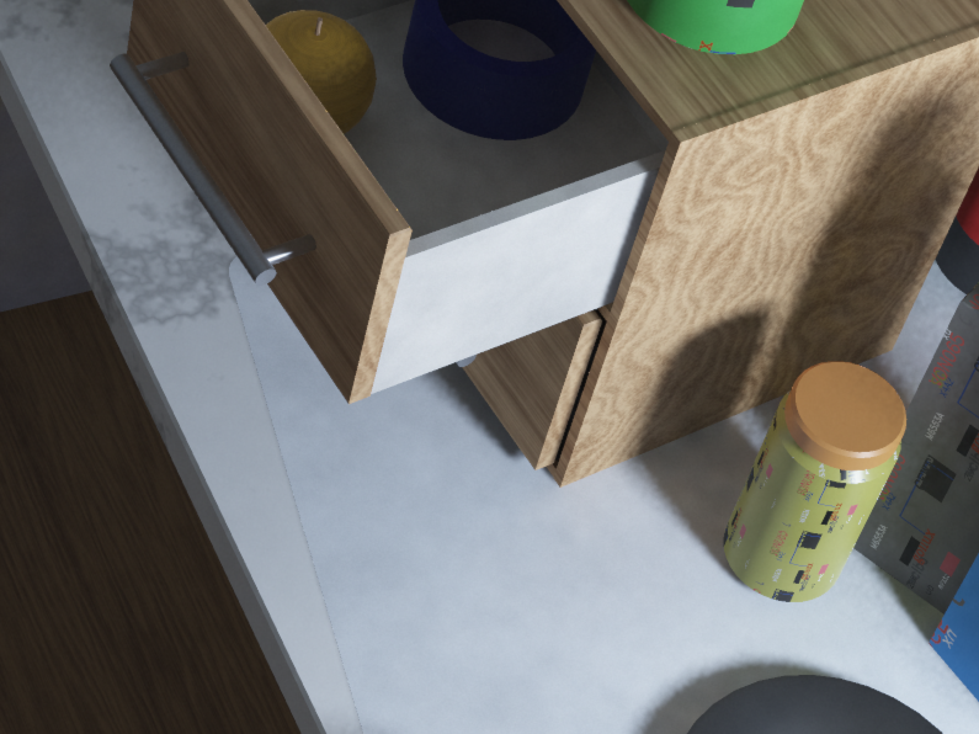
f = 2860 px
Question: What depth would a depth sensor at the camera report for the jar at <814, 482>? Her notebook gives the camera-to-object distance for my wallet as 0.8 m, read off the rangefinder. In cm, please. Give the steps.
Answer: True span ≈ 6.4 cm
Edge pixels: (758, 454), (872, 509)
Apparent span = √((872 - 758)² + (509 - 454)²) = 127 px
Depth = focal length × true span / apparent span = 2860 × 6.4 / 127 = 144.1 cm
